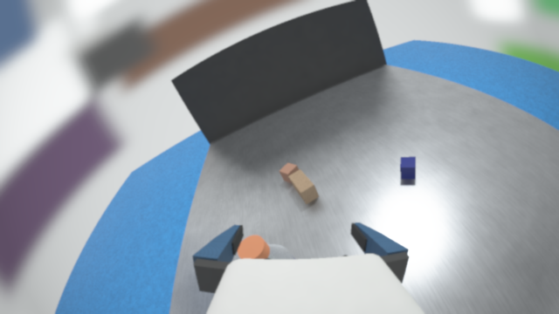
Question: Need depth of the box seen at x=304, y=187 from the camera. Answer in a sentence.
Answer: That's 0.381 m.

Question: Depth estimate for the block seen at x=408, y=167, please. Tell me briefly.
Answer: 0.31 m, roughly.

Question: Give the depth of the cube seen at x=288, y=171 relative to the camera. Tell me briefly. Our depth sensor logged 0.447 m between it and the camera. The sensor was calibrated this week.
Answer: From what you told me, 0.447 m.

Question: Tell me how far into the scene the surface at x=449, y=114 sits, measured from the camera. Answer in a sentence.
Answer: The depth is 0.396 m.

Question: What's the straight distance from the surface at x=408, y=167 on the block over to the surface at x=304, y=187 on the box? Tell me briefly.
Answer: 0.192 m

